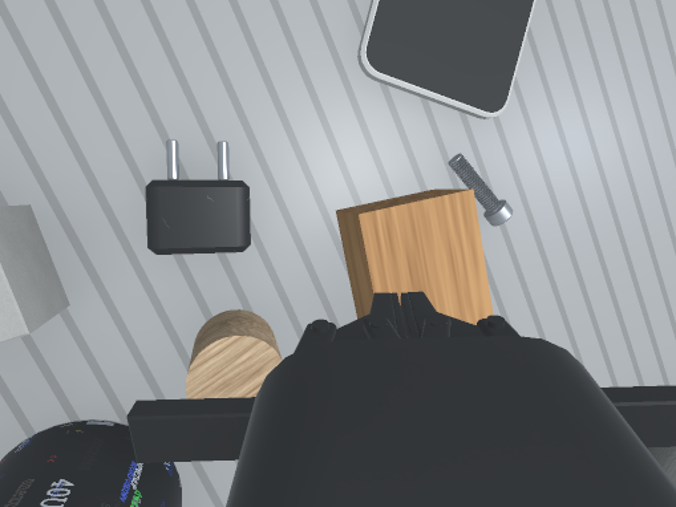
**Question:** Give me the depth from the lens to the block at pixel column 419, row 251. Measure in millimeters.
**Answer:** 183 mm

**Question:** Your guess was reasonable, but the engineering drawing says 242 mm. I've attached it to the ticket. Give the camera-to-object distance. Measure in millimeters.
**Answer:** 242 mm

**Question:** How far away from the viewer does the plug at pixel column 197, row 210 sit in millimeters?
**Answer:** 247 mm

